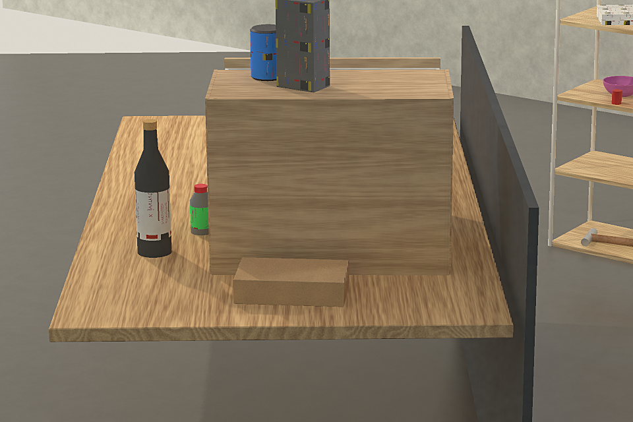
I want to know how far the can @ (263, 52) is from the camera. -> about 12.8 feet
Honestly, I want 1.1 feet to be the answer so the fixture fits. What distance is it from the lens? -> about 12.8 feet
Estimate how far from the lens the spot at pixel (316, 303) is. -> about 12.3 feet
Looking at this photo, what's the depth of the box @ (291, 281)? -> about 12.3 feet
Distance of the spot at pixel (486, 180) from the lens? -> about 14.4 feet
